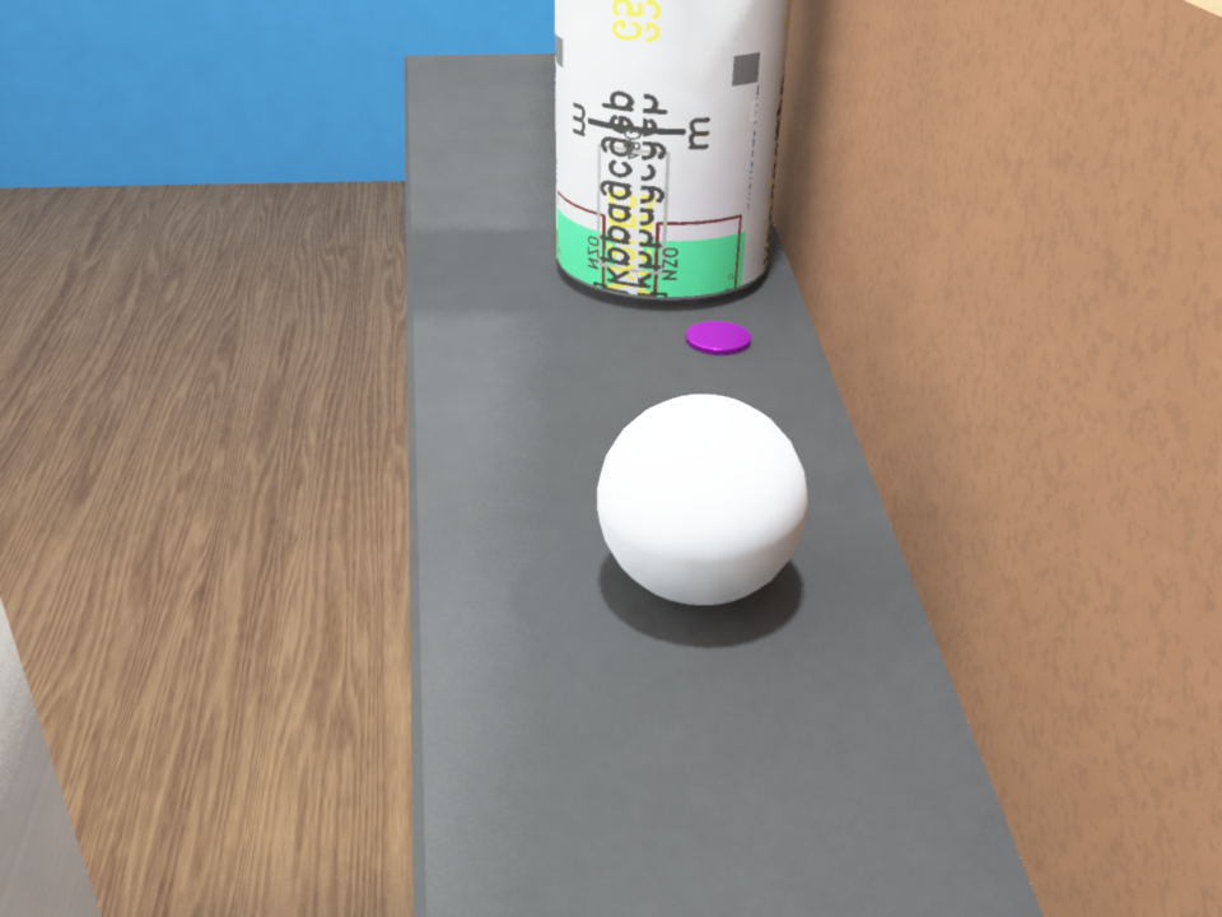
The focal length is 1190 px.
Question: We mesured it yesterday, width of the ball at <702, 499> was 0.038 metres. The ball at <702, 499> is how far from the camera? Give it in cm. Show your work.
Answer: Physical size ≈ 3.8 cm (your figure)
Endpoints: (628, 574), (776, 426)
Size in pixels = √((776 - 628)² + (574 - 426)²) = 209 px
Distance from the camera = focal length × physical size / size in pixels = 1190 × 3.8 / 209 = 21.6 cm
